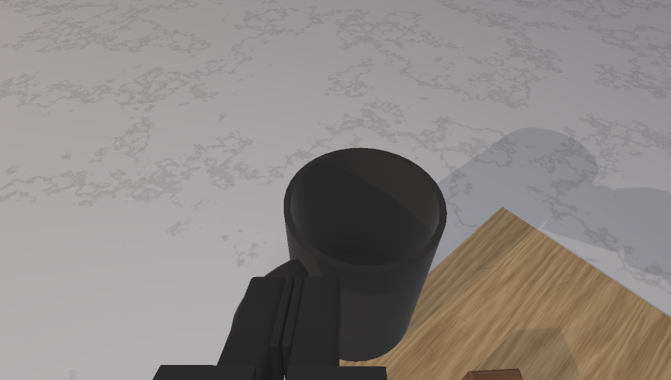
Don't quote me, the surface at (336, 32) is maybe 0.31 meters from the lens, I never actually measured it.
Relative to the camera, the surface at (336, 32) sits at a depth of 0.474 meters.
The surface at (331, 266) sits 0.143 meters from the camera.
